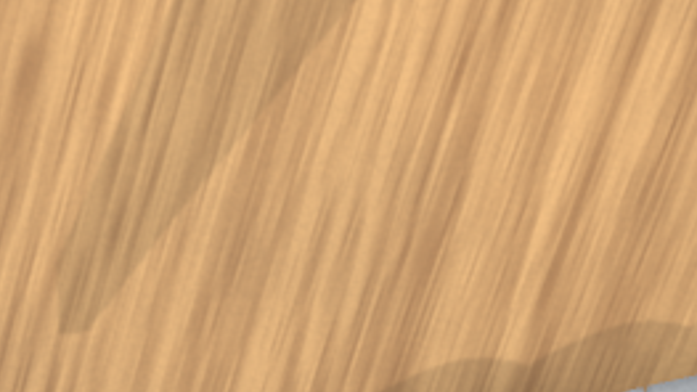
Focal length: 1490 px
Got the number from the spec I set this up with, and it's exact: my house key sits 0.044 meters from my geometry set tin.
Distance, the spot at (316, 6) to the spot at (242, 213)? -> ~0.027 meters
